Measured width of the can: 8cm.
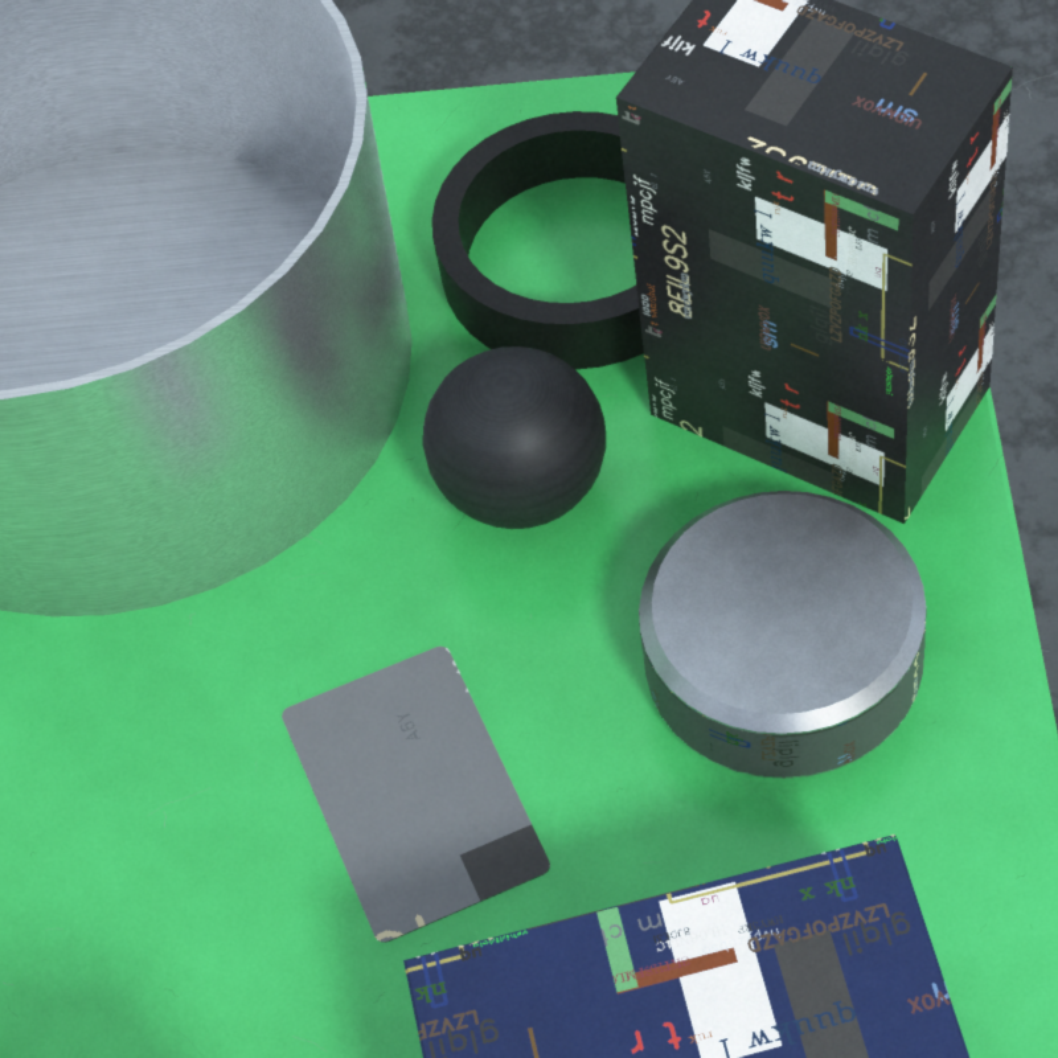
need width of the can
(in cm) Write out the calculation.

Physical size ≈ 8.0 cm, as given
So the width is 8.0 cm.
